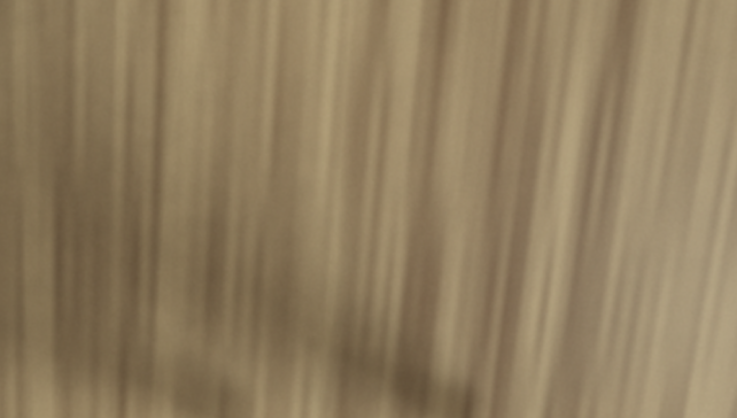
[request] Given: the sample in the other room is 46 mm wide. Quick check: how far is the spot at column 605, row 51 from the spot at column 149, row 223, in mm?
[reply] 95 mm
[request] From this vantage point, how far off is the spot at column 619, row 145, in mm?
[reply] 111 mm
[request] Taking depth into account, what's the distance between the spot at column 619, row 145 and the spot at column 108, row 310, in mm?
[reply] 107 mm
